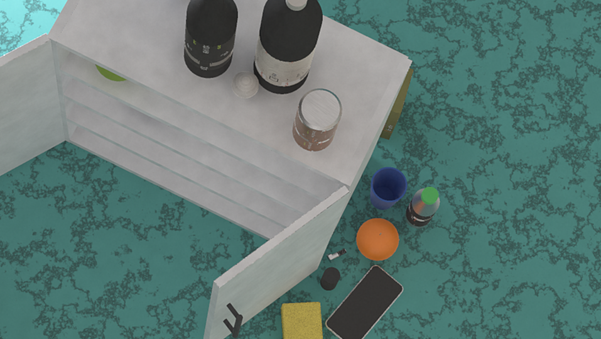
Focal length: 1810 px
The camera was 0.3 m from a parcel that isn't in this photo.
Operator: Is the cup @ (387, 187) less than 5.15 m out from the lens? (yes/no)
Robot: Yes.
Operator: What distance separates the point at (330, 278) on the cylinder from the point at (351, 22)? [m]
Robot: 0.52 m.
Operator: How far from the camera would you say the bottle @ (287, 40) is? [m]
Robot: 2.62 m.
